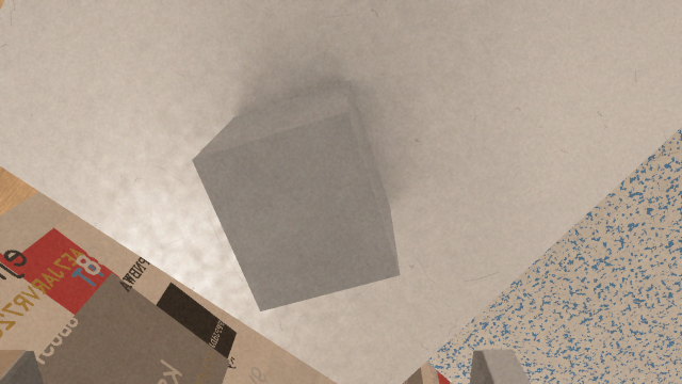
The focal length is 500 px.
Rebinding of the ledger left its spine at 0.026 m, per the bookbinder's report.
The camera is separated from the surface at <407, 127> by 0.239 m.
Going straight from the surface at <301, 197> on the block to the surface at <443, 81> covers 0.094 m.
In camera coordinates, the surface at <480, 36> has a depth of 0.223 m.
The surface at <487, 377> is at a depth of 0.095 m.
